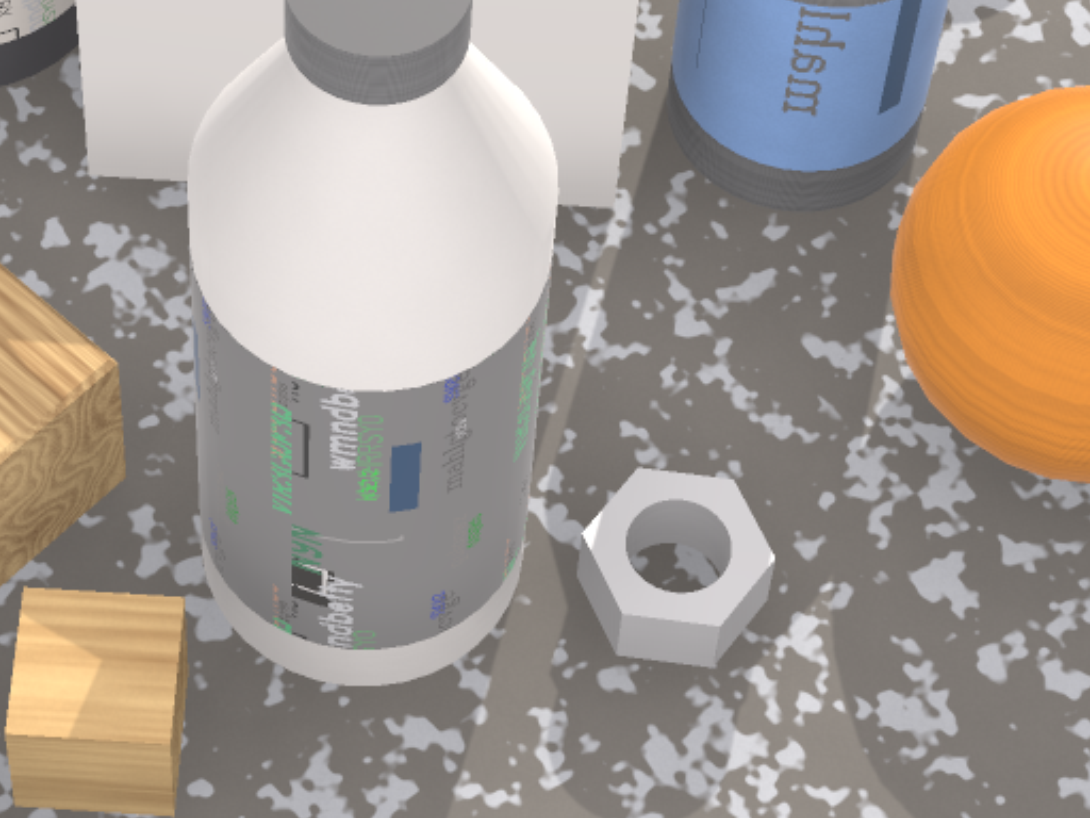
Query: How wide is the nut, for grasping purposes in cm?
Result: 3.6 cm
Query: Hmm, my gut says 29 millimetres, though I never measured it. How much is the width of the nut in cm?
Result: 3.6 cm
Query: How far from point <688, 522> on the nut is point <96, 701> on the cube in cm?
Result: 12.4 cm
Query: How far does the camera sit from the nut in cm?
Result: 74.5 cm
